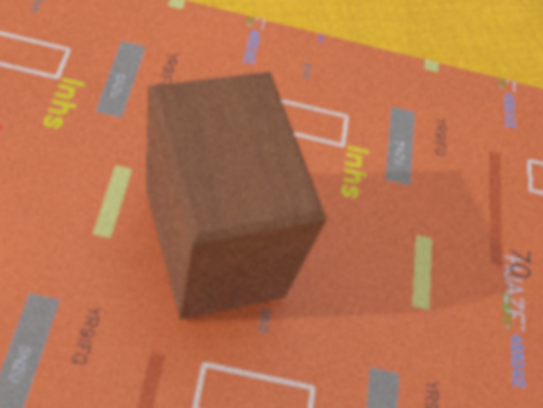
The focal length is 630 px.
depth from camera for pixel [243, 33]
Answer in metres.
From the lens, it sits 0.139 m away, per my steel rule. 0.139
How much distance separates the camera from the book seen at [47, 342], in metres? 0.097
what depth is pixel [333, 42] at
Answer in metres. 0.143
